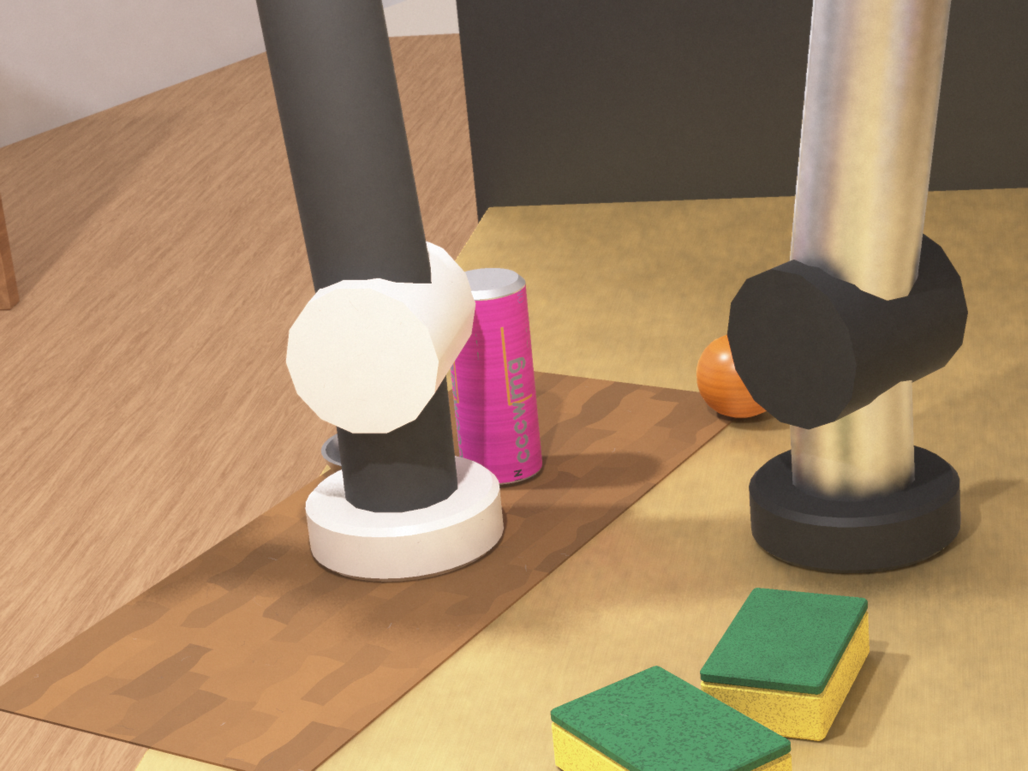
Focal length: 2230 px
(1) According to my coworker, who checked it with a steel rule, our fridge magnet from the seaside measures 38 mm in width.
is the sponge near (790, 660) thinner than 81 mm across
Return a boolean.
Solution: True
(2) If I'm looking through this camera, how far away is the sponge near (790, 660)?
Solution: The camera is separated from the sponge near (790, 660) by 1123 mm.
